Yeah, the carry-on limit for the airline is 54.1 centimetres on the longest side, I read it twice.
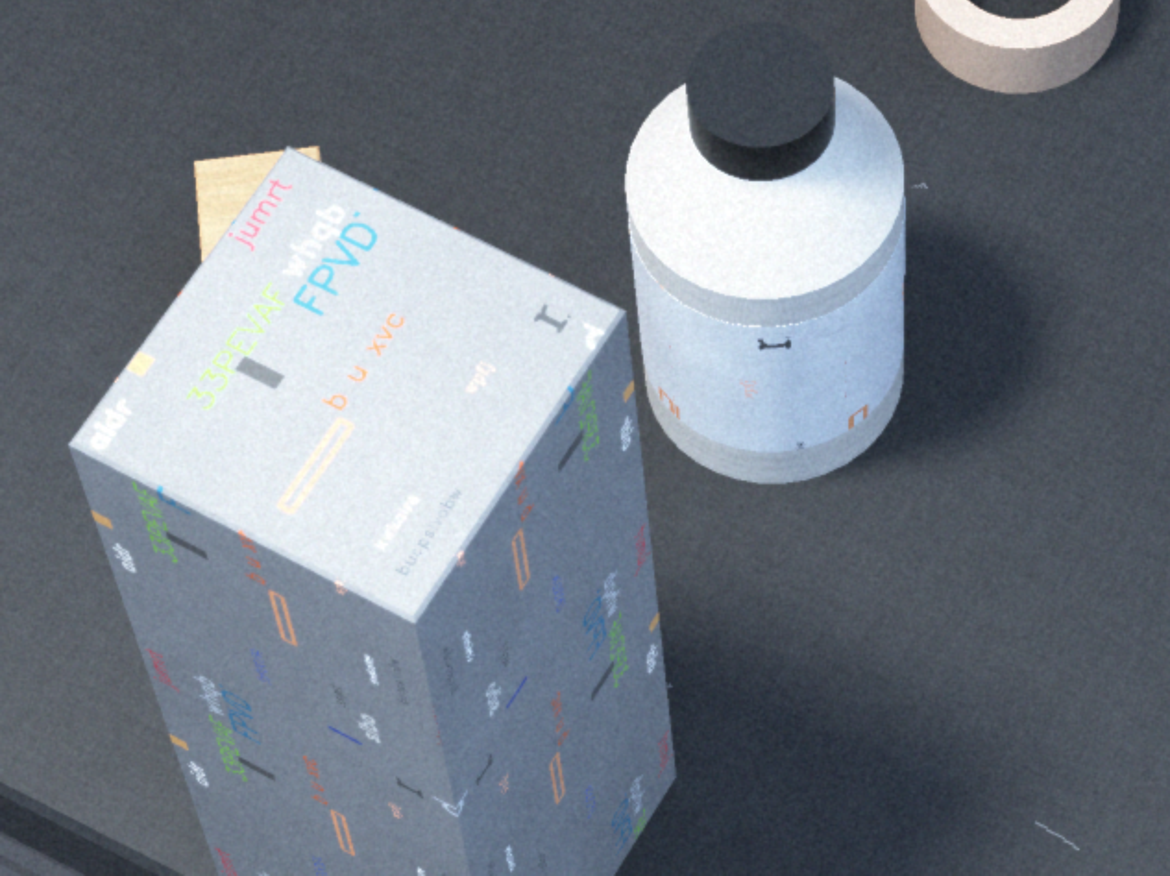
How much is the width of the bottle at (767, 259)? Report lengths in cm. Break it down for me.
Distance: about 90.3 cm
Opposite edges: (633, 253), (902, 253)
Span in the image = 902 - 633 = 269 px
Focal length: about 4330 px
Actual span = distance * span in the image / focal length = 90.3 * 269 / 4330 = 5.6 cm
